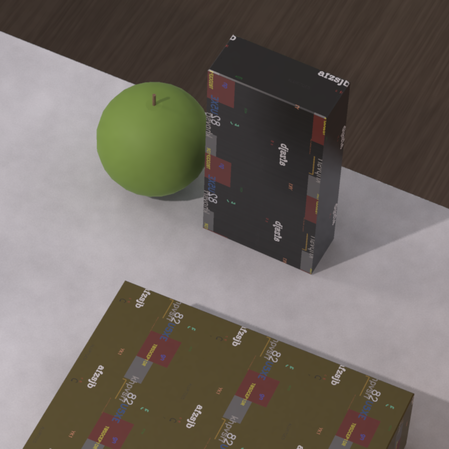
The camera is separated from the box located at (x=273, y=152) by 1.54 metres.
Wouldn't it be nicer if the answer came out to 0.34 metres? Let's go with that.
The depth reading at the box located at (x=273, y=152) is 1.54 metres.
